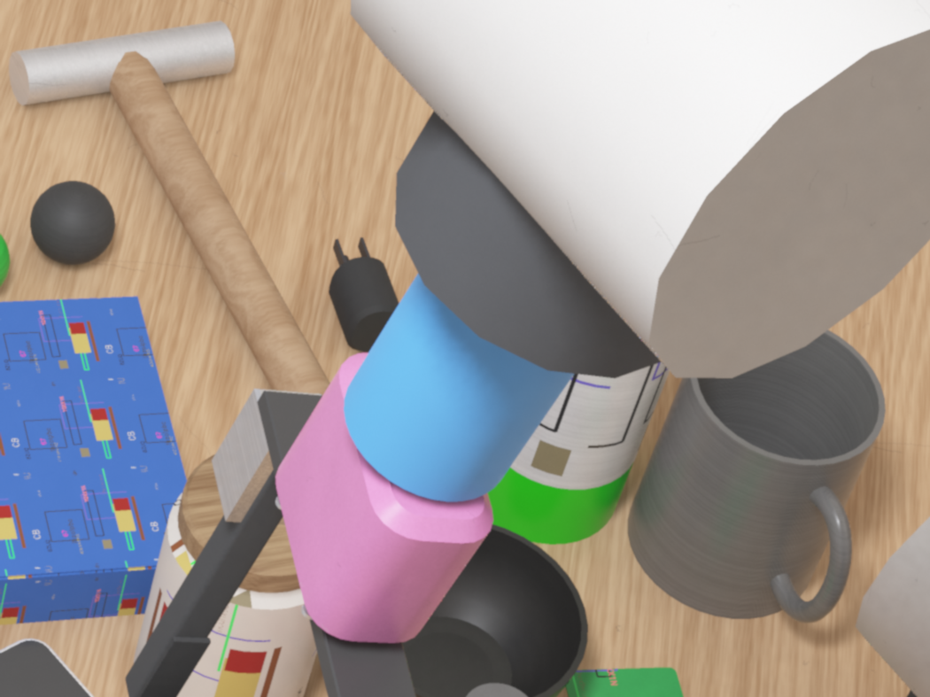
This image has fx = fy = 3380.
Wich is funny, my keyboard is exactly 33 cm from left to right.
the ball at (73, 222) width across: 4 cm
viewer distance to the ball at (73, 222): 158 cm
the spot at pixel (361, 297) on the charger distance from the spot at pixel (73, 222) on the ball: 14 cm
